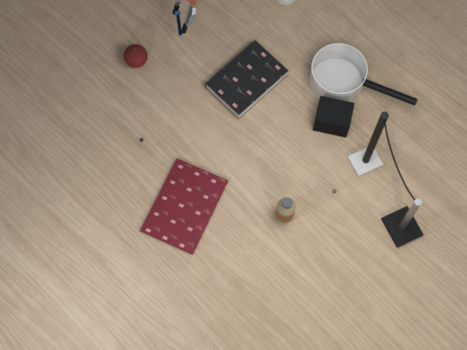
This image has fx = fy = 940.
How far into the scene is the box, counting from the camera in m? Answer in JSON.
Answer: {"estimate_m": 2.78}
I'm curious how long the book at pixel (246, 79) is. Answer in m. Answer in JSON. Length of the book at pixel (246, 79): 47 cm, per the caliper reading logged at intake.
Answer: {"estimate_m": 0.47}
